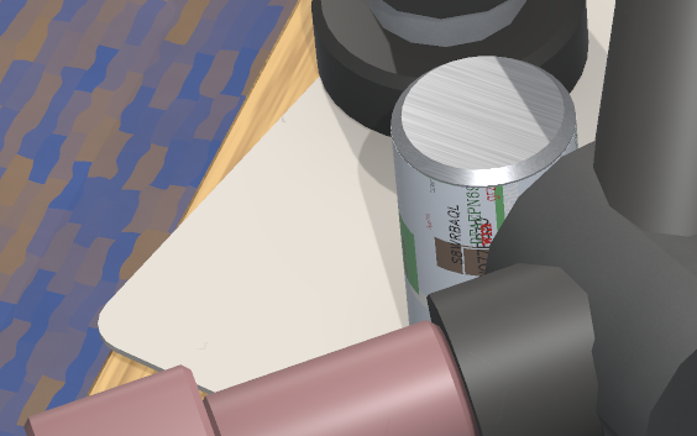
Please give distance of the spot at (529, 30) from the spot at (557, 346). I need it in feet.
Around 1.4 ft, point to point.
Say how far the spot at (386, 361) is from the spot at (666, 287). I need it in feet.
Around 0.3 ft, point to point.
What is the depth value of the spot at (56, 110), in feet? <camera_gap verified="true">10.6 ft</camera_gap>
You said it's 10.6 ft.
